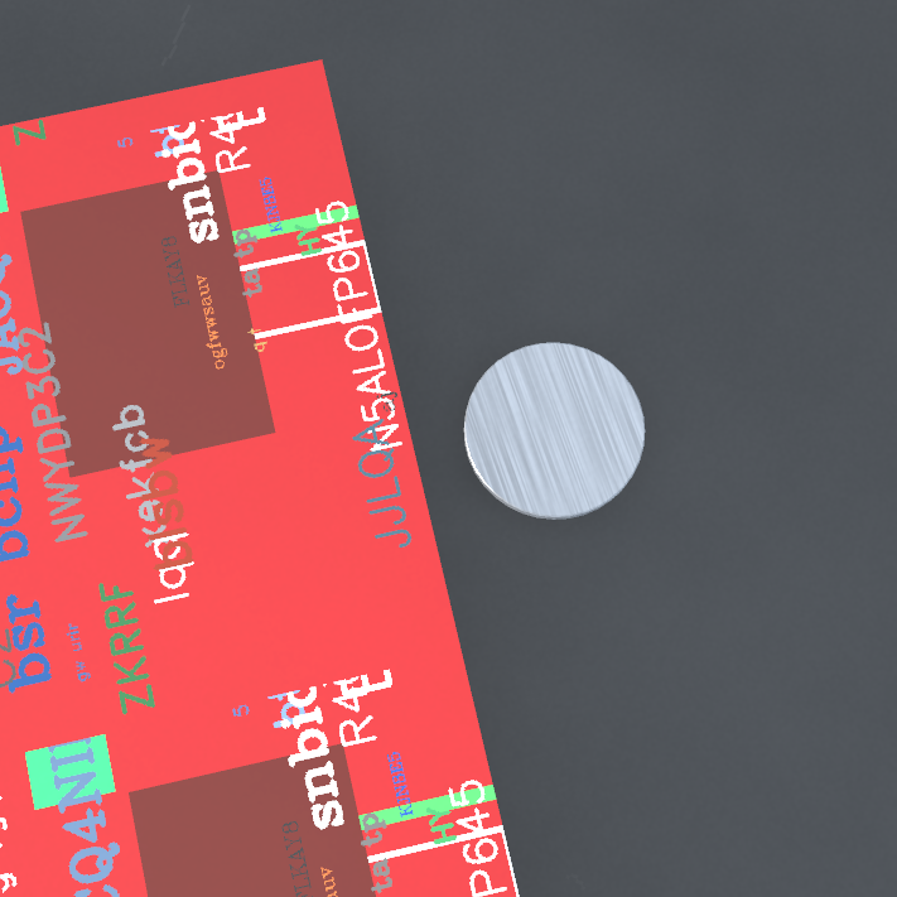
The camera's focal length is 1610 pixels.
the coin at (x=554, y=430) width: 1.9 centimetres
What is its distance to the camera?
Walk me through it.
True size ≈ 1.9 cm (from the question)
Opposite edges: (464, 430), (644, 430)
Size in the image = 644 - 464 = 180 px
Distance from the camera = focal length × true size / size in the image = 1610 × 1.9 / 180 = 17.0 cm
